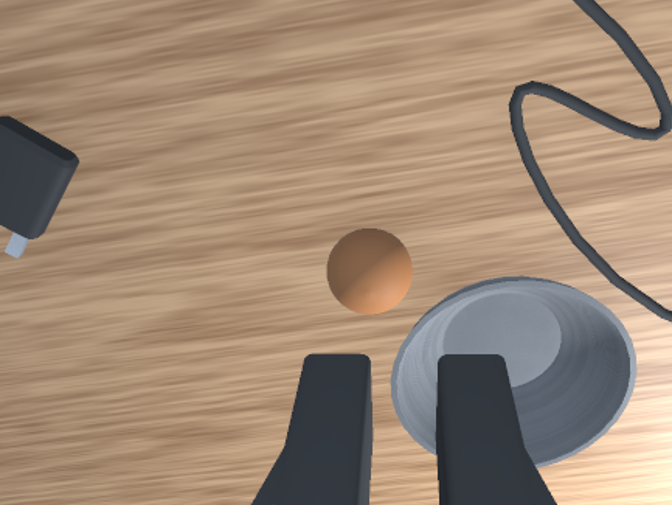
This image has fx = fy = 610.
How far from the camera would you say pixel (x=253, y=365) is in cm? 34.3
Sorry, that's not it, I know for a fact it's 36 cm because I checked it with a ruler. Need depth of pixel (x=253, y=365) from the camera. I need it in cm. 36
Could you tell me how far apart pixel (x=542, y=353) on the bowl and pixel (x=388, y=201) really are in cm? 12.5
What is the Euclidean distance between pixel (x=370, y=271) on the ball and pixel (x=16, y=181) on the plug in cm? 16.8
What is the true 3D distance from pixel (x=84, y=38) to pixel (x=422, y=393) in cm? 23.9
